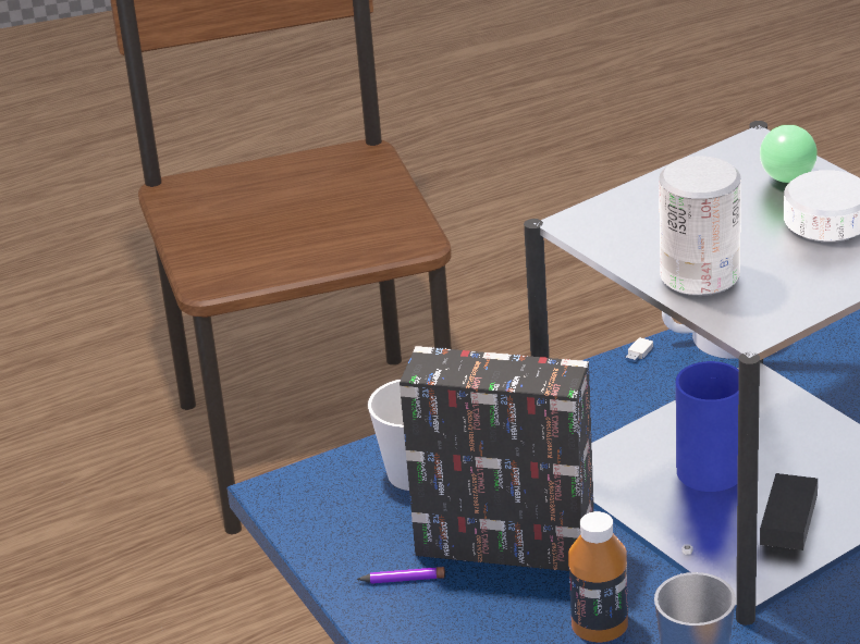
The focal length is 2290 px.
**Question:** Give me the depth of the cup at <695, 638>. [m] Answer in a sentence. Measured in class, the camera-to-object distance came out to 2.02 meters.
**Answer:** The z-distance from the camera to the cup at <695, 638> is 2.02 meters.

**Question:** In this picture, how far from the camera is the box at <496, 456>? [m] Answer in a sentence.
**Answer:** The z-distance from the camera to the box at <496, 456> is 2.18 meters.

